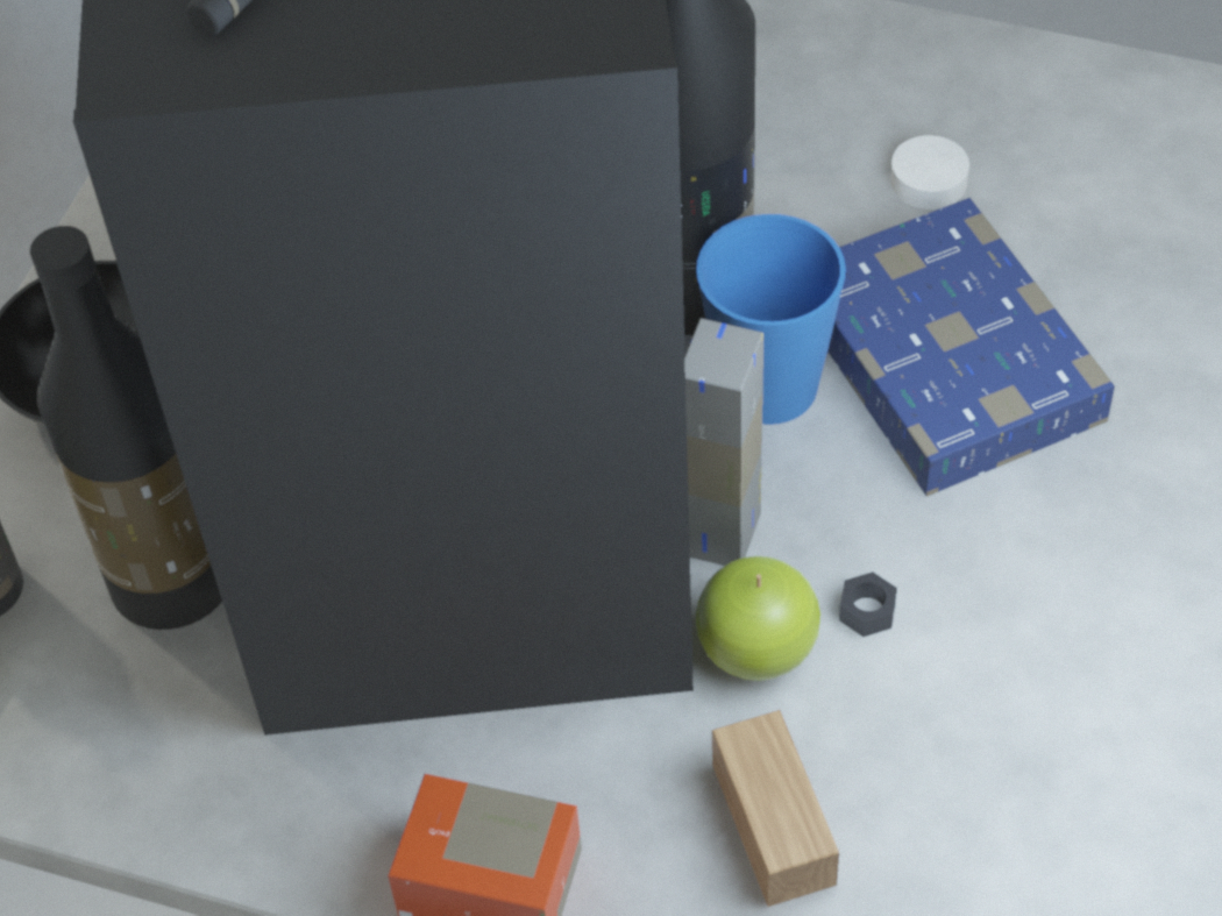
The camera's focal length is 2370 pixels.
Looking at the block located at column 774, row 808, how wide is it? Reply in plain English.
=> Edge to edge, the block located at column 774, row 808 spans 0.05 m.
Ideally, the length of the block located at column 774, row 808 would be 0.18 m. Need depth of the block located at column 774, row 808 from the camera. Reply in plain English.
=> The depth of the block located at column 774, row 808 is 1.3 m.
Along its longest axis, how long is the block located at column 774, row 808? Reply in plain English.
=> The true length of the block located at column 774, row 808, not its pixel size, is 0.1 m.
